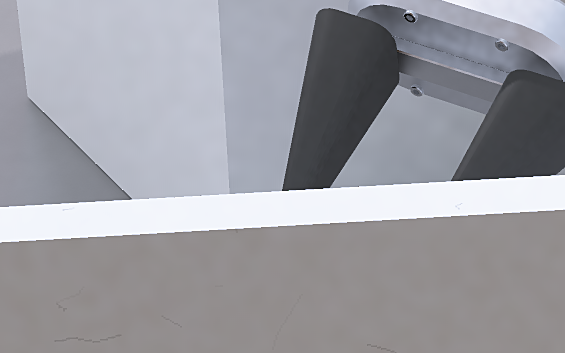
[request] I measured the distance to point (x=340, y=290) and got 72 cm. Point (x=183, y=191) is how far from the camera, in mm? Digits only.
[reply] 1239
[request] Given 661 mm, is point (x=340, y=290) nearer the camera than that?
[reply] no
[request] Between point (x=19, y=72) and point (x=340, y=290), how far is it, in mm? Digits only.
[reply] 807
